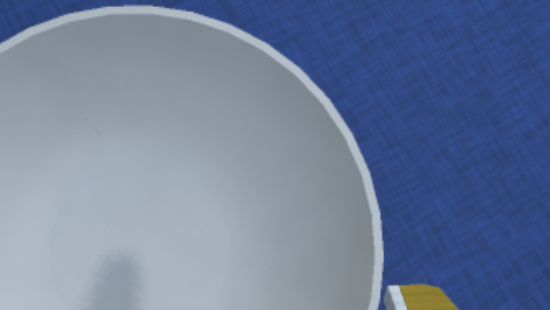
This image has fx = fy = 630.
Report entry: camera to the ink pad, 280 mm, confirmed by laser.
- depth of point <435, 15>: 291 mm
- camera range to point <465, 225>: 275 mm
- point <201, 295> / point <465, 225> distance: 114 mm
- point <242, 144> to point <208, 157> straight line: 16 mm
